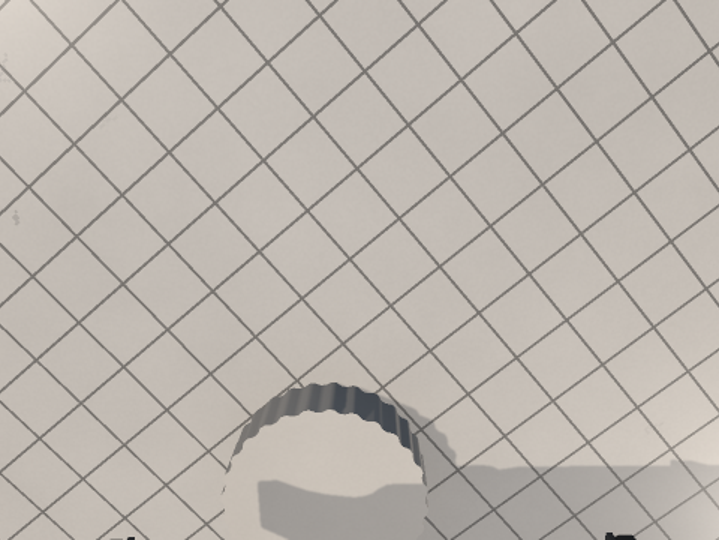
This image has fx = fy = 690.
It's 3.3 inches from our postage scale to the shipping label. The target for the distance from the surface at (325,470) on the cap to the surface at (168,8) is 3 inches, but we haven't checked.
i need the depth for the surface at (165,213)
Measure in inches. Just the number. 5.9
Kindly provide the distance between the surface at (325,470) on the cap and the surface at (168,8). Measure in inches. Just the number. 4
